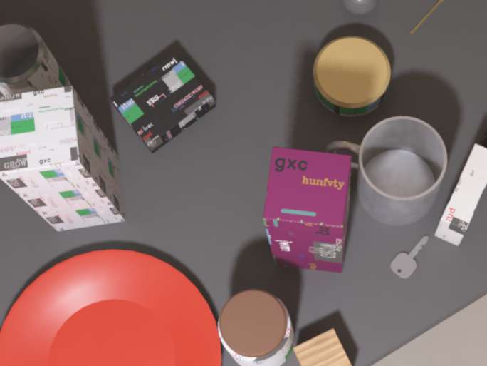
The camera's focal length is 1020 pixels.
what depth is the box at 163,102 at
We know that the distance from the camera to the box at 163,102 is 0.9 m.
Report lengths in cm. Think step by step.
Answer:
Distance from the camera = 90.0 cm (from the question)
So the depth is 90.0 cm.
